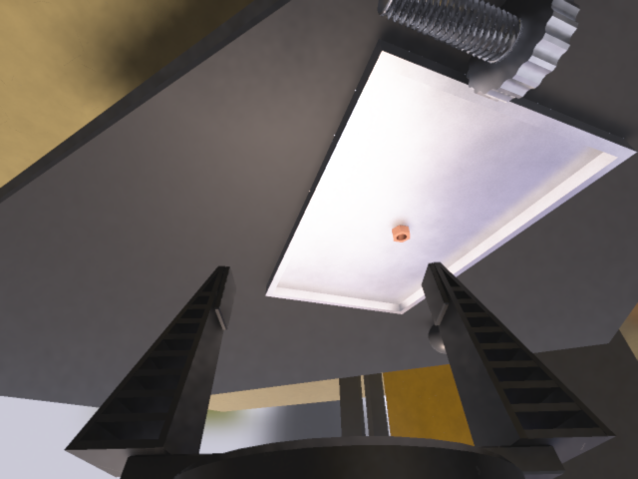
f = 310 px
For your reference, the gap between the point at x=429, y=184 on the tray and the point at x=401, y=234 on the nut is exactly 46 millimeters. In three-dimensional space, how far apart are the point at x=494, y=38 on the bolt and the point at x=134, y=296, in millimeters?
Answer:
371 millimeters
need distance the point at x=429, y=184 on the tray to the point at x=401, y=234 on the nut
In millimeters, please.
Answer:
46 millimeters
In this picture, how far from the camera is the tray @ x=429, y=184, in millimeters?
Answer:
199 millimeters
